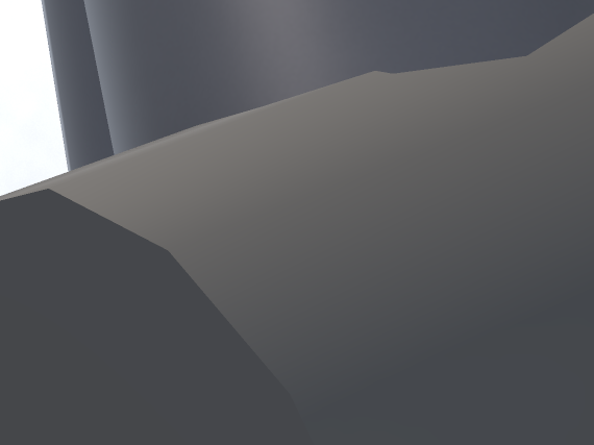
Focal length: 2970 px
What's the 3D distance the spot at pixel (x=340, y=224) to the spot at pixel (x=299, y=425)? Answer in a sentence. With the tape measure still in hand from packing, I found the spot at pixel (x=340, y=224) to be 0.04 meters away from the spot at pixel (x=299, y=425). The answer is 0.04 meters.
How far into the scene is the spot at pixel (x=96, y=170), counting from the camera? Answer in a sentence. The camera is 0.479 meters from the spot at pixel (x=96, y=170).
